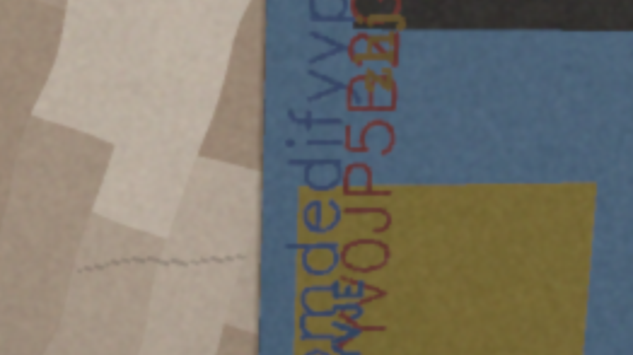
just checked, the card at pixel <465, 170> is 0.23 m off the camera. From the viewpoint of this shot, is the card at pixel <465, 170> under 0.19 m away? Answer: Nope
